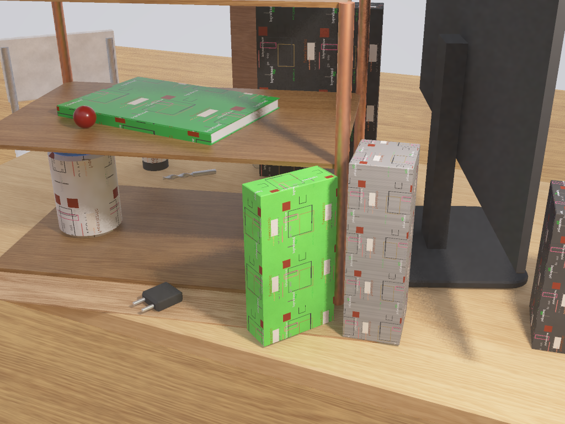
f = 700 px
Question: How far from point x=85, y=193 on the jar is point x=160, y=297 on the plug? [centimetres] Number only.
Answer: 21.1

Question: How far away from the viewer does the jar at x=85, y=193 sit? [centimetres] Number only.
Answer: 93.5

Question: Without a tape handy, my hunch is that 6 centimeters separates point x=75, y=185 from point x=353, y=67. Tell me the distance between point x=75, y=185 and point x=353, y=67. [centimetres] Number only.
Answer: 45.3

